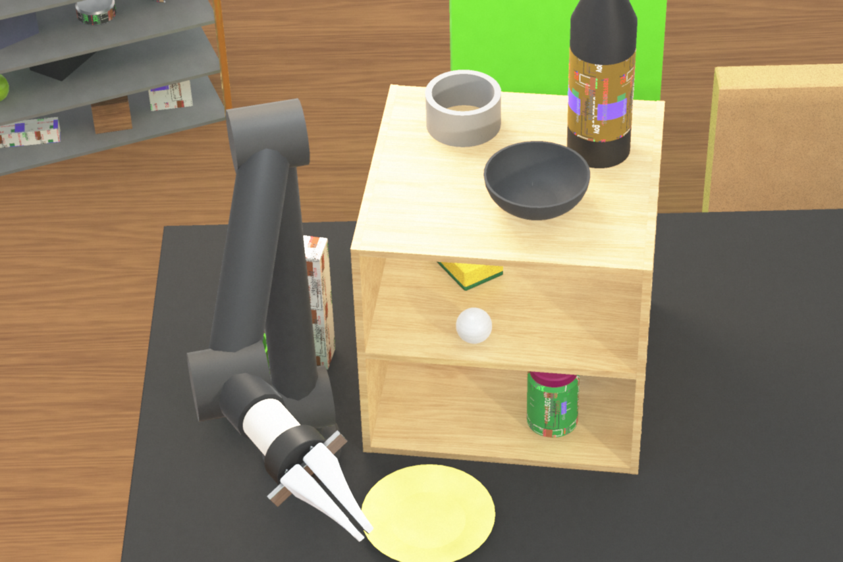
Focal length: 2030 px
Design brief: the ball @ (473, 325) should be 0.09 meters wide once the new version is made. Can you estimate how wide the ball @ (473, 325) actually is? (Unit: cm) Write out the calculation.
Distance ≈ 239.1 cm
Edges: (456, 325), (491, 325)
Size in pixels = 491 − 456 = 35 px
True size = distance × size in pixels ÷ focal length = 239.1 × 35 ÷ 2030 = 4.1 cm
